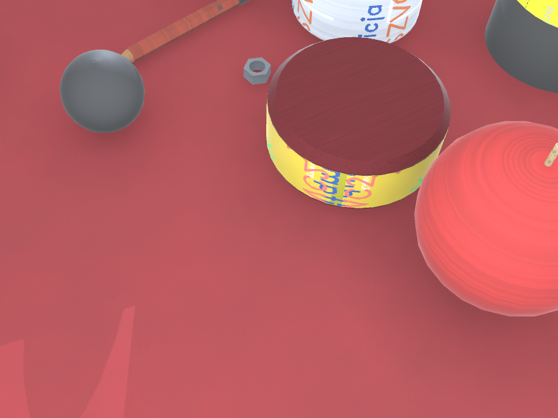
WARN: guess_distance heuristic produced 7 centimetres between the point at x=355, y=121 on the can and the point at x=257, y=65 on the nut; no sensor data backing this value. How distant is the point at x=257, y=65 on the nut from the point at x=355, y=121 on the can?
8.6 centimetres.

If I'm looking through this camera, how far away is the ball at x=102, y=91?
29.4 centimetres.

